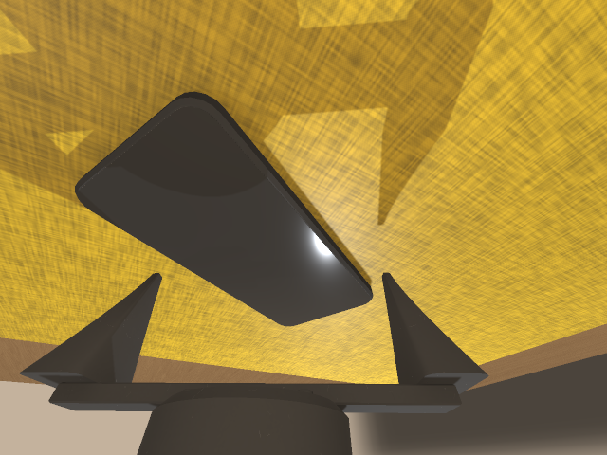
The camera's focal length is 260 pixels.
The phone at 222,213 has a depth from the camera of 4.2 inches.
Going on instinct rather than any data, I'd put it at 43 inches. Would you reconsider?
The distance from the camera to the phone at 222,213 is 4.2 inches.
